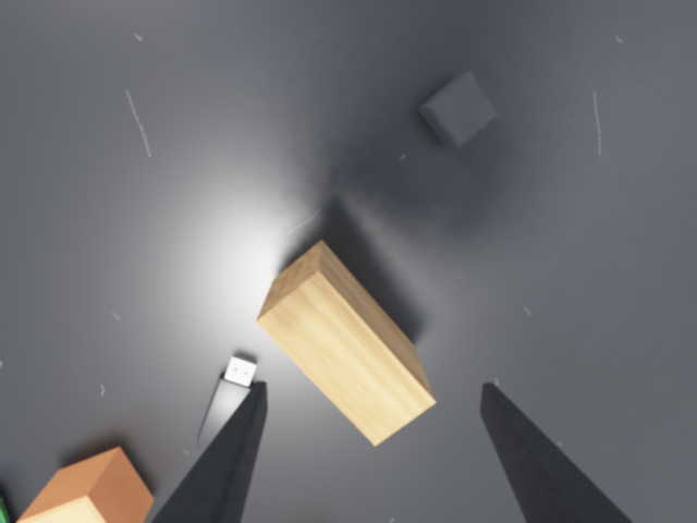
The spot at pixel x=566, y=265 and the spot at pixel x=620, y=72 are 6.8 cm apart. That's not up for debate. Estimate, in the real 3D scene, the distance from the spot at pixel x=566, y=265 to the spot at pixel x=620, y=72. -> 6.8 cm
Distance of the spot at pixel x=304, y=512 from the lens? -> 20.1 cm
